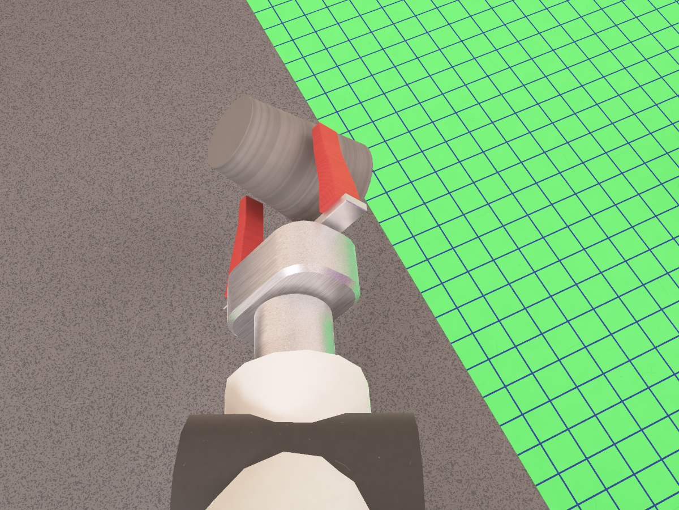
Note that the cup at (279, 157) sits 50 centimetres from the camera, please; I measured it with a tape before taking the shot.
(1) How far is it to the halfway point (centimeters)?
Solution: 25 centimetres
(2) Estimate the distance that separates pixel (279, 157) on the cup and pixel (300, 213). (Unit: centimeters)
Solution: ~4.5 centimetres
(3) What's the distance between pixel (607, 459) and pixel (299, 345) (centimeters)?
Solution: ~93.8 centimetres
